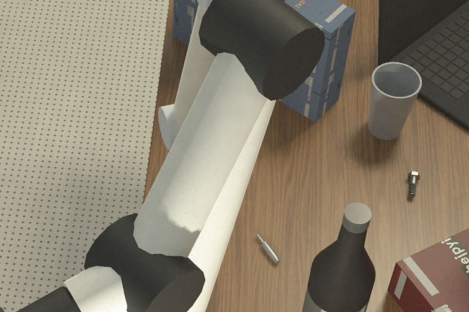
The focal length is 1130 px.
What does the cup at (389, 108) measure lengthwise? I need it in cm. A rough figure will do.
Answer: It comes to about 11 centimetres.
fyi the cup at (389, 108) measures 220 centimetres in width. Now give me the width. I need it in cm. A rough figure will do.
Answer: It looks closer to 6 centimetres, so I'd double-check that 220 centimetres.
